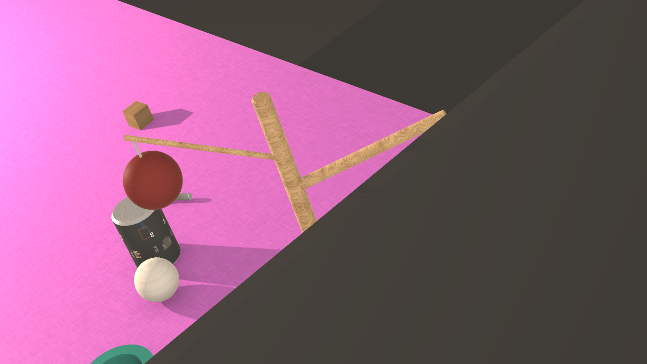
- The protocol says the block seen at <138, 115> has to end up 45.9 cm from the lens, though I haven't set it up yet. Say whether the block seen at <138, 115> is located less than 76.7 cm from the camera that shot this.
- no
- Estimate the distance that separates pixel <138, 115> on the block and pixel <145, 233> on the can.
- 44.4 cm
